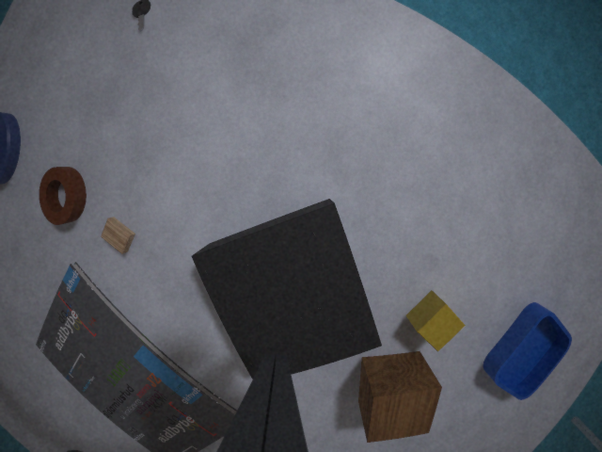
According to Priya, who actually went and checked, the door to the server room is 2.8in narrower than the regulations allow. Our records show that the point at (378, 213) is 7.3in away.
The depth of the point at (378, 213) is 7.3in.
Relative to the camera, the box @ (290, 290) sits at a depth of 6.3in.
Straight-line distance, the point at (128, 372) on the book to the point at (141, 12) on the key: 11.4in.
